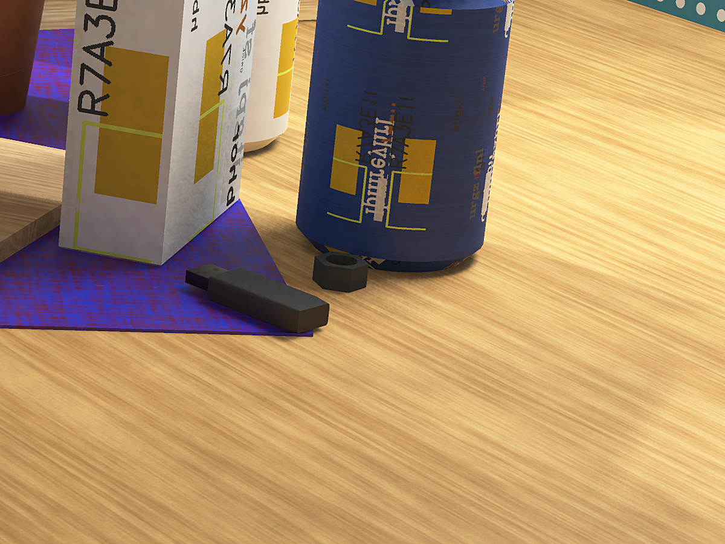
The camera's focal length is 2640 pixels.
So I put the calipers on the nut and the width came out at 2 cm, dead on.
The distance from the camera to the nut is 98 cm.
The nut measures 2 cm across.
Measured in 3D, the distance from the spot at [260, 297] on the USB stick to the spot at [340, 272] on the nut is 5 cm.
